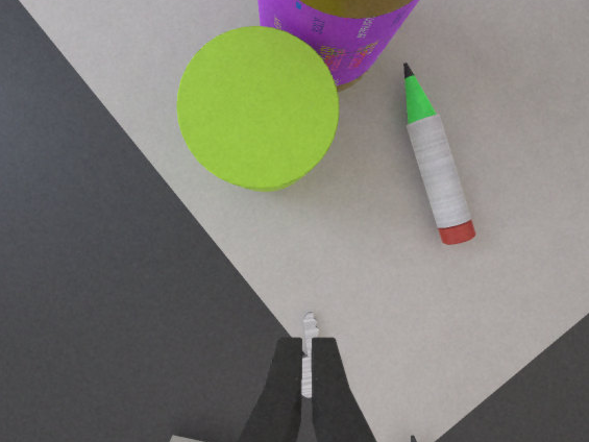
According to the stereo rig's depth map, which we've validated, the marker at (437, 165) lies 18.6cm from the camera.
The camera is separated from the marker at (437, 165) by 18.6cm.
